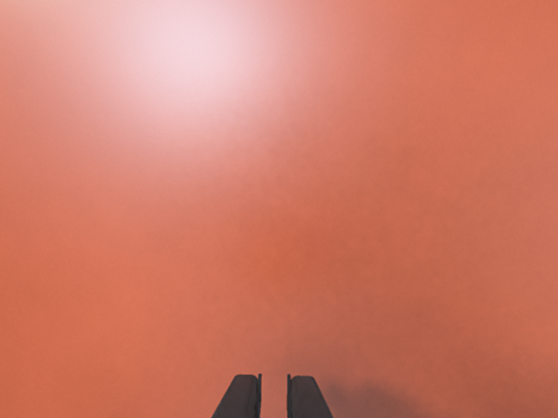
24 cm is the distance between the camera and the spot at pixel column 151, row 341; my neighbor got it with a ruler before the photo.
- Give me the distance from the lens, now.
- 24 cm
